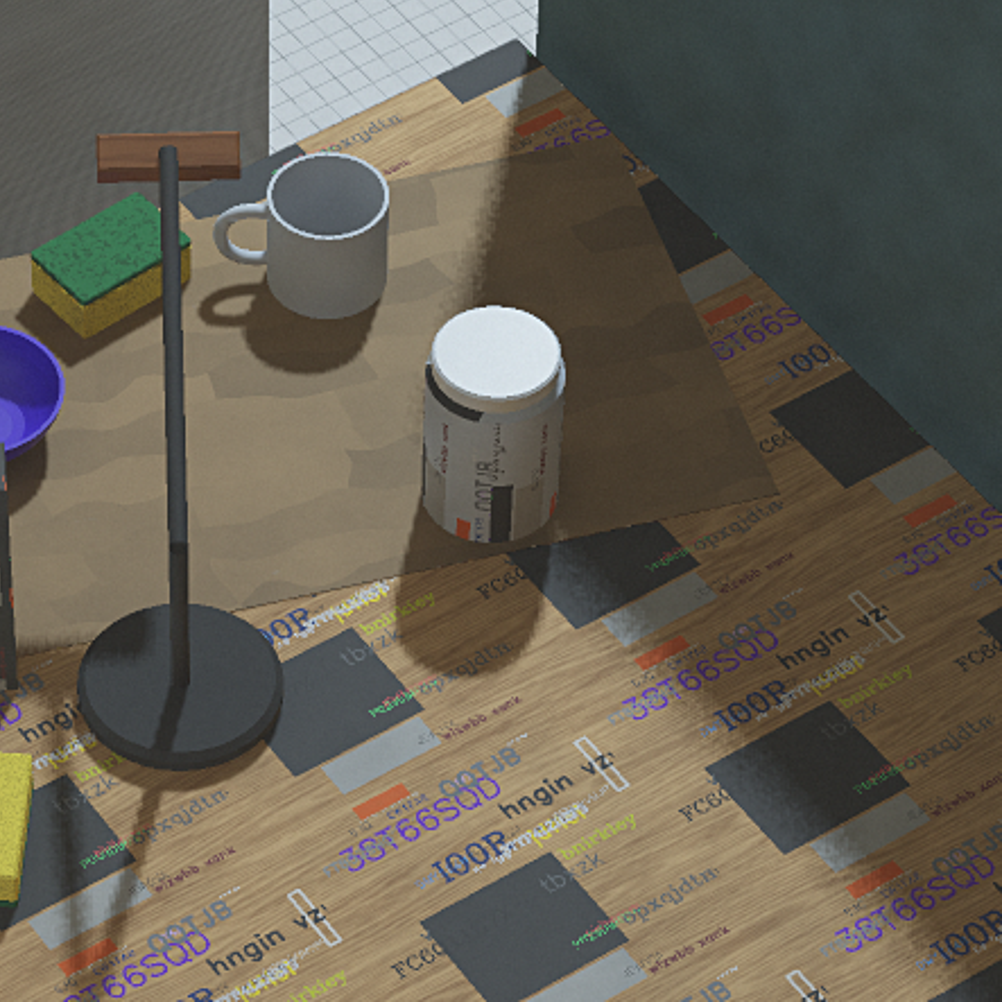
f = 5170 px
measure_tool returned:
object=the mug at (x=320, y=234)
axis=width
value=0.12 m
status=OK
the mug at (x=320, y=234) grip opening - 0.12 m
